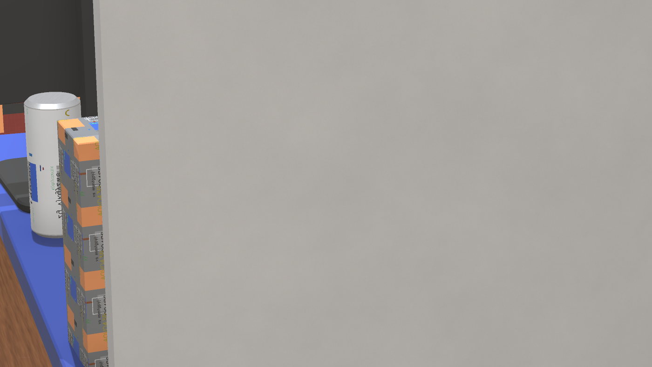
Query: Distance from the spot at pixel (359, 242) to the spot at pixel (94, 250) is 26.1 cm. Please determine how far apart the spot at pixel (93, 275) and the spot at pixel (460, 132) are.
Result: approx. 31.8 cm
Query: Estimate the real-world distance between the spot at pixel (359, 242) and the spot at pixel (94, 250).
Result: 26.1 cm
